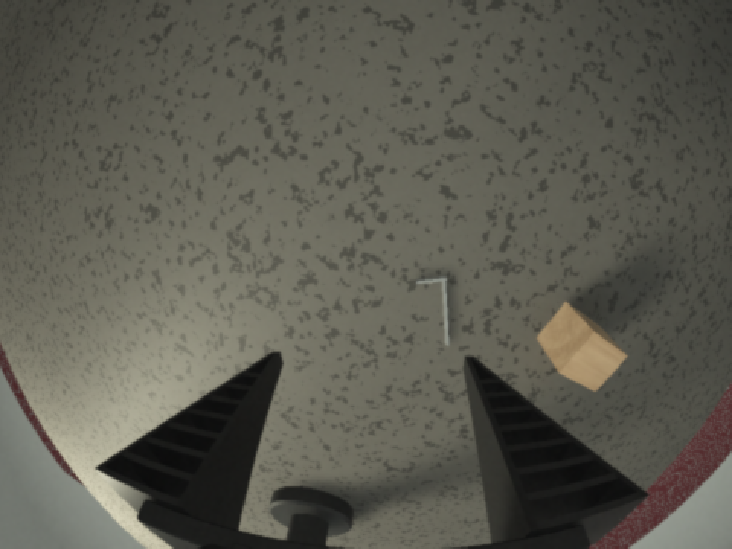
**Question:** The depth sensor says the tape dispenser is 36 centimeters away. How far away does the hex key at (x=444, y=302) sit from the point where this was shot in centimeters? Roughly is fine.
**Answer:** 18

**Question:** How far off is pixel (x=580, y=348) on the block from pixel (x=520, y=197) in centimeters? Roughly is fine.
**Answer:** 9

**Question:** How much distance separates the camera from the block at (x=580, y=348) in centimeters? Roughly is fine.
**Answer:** 14

